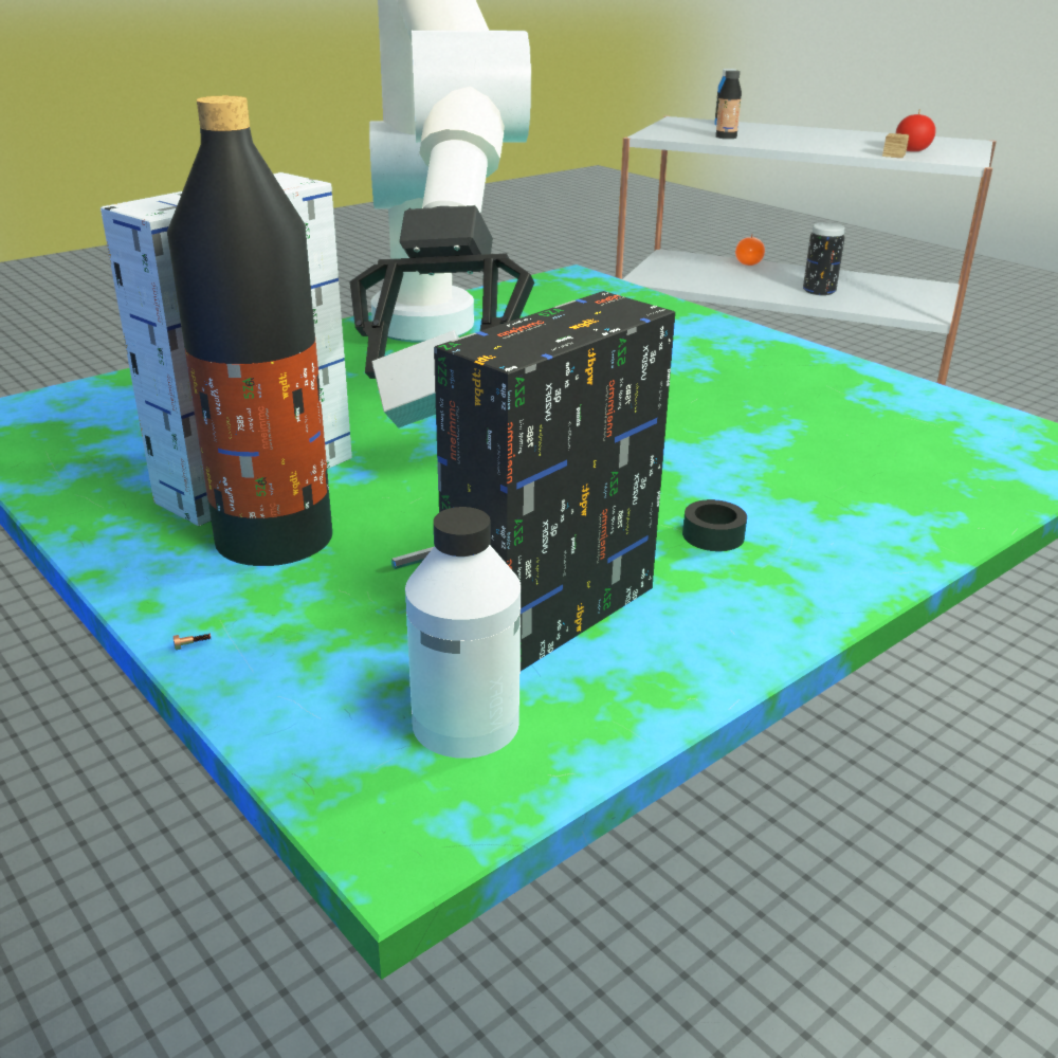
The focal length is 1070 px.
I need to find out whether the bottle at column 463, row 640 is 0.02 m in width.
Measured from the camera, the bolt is 0.69 m away.
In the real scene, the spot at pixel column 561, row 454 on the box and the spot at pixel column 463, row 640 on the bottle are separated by 0.13 m, point to point.
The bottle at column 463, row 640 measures 0.06 m across.
